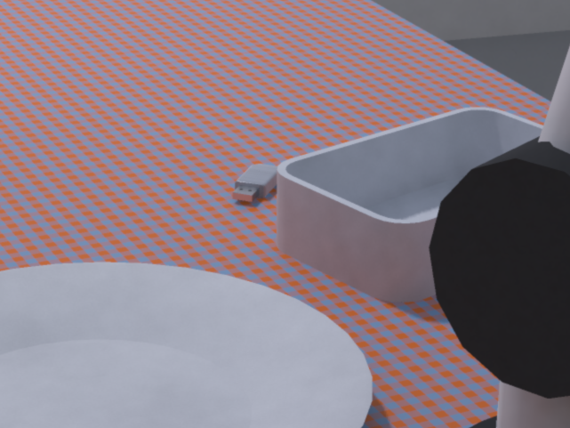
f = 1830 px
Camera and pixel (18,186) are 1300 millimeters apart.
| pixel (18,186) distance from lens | 1300 millimeters |
